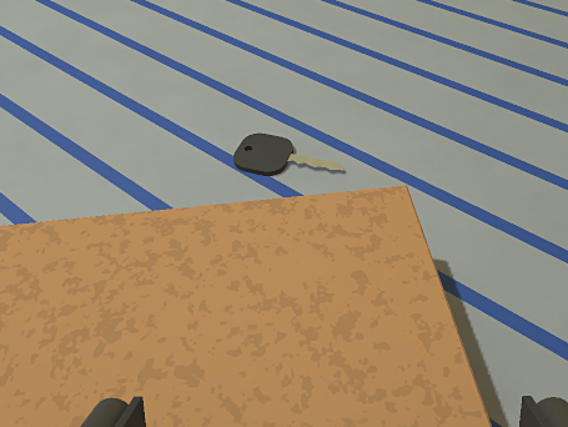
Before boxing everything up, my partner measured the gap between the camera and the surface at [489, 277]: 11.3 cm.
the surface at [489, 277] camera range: 11.3 cm
